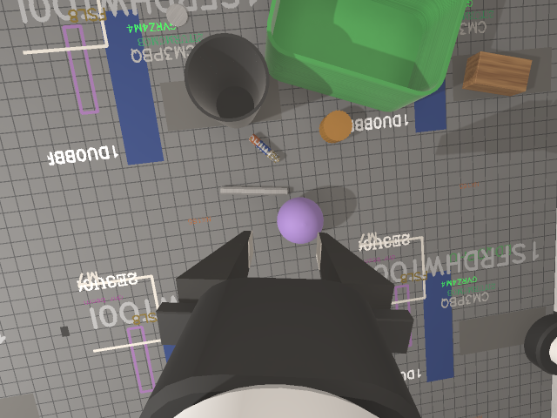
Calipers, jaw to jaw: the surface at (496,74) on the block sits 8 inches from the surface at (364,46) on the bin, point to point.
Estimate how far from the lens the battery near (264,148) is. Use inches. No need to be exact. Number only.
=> 15
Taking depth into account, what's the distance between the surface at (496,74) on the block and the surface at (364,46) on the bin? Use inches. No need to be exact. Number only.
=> 8
